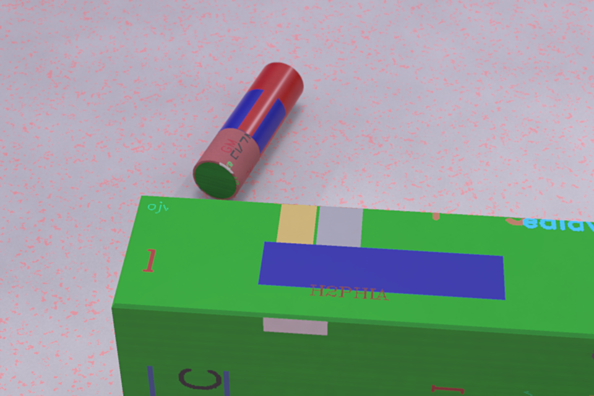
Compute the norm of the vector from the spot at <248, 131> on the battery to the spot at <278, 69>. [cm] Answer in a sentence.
Taking depth into account, the spot at <248, 131> on the battery and the spot at <278, 69> are 3.9 centimetres apart.
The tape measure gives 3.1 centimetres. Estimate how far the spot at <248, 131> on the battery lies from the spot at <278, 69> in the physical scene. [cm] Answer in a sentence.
The direct distance between the spot at <248, 131> on the battery and the spot at <278, 69> works out to 3.1 centimetres.
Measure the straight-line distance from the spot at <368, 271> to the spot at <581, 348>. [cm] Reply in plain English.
Straight-line distance, the spot at <368, 271> to the spot at <581, 348>: 4.4 centimetres.
